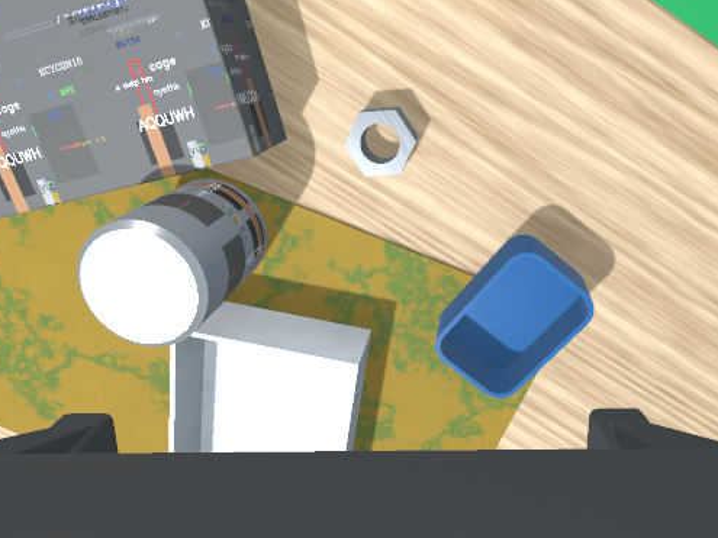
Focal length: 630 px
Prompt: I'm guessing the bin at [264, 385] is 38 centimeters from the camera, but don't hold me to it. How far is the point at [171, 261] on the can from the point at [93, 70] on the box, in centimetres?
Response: Somewhere around 11.4 centimeters.

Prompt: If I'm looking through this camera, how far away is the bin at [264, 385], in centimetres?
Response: About 48.2 centimeters.

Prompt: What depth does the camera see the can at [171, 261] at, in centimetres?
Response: I'd estimate 33.8 centimeters.

